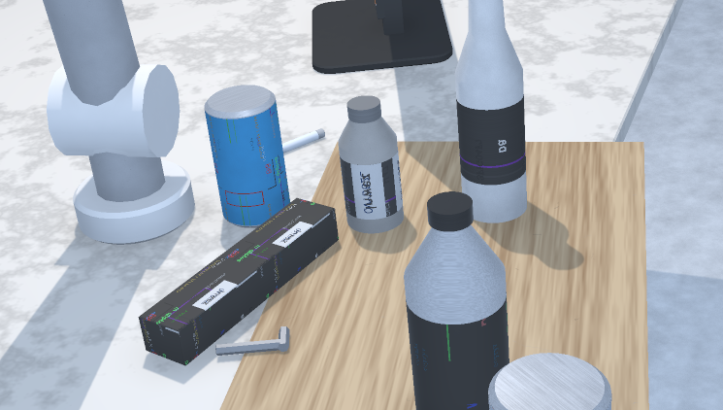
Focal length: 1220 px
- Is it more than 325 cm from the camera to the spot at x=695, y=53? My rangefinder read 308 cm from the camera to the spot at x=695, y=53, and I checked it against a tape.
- No.
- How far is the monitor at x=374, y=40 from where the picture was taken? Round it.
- Approx. 137 cm.
